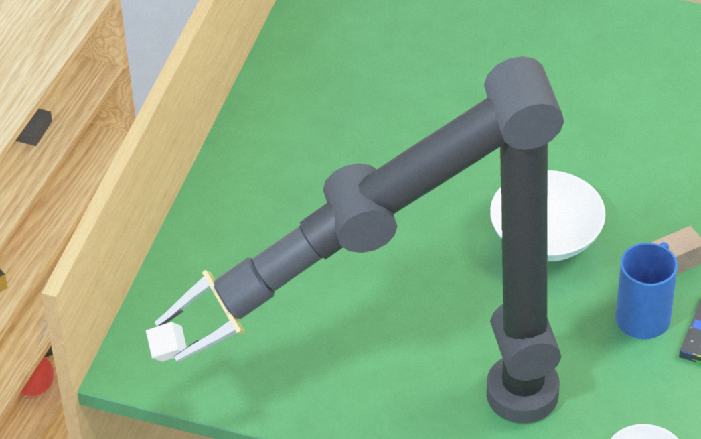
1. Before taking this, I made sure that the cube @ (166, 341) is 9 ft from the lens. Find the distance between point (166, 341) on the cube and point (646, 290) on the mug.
2 ft
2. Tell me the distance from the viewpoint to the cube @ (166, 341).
9 ft
